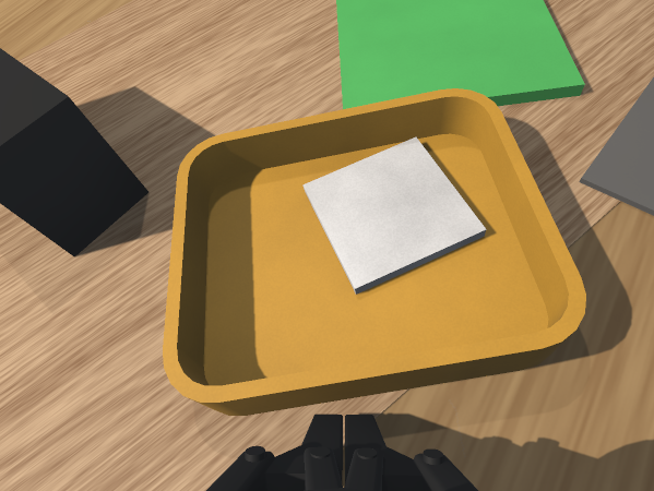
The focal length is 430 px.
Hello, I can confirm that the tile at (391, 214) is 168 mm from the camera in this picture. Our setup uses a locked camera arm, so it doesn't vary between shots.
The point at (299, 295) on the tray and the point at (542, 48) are 165 mm apart.
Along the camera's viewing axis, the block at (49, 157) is 162 mm out.
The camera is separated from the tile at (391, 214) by 168 mm.
